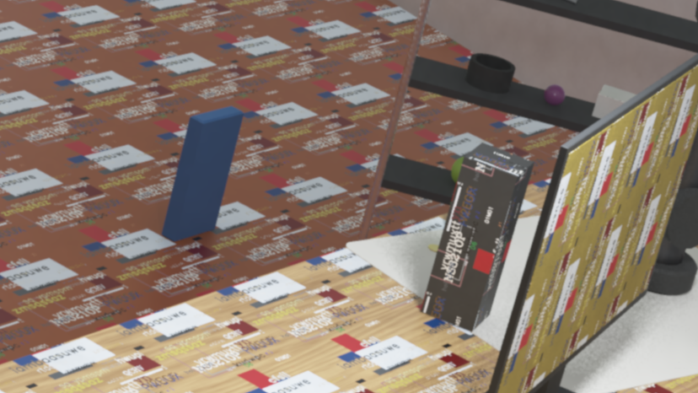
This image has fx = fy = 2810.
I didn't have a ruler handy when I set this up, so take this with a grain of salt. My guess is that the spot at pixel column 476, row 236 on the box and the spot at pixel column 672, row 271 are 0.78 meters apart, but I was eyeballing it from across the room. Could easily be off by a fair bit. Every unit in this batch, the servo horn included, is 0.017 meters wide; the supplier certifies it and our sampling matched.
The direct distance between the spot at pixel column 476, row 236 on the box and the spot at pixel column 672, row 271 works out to 0.4 meters.
